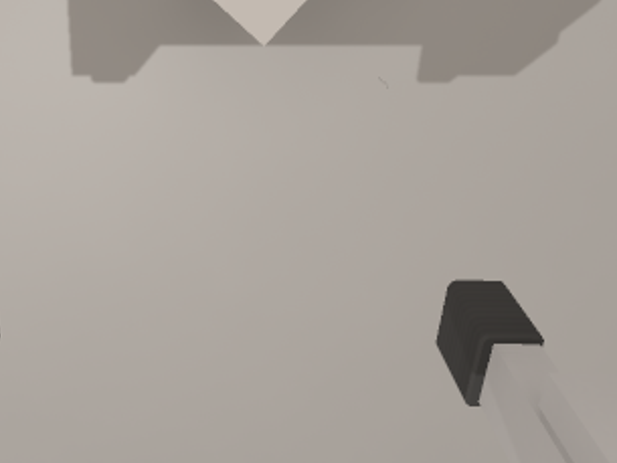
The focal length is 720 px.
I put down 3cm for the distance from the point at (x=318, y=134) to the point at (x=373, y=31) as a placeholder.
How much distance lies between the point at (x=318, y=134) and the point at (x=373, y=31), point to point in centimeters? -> 3.3
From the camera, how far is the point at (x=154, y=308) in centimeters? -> 24.2
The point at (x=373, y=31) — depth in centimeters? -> 21.1
